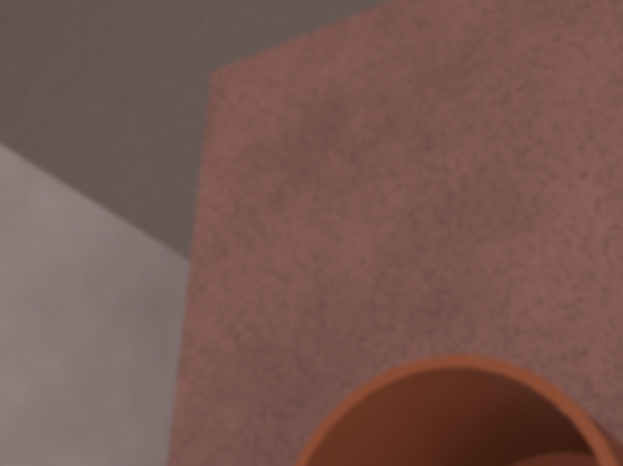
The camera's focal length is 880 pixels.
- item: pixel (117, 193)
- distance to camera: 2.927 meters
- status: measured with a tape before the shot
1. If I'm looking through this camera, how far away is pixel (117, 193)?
2.927 meters
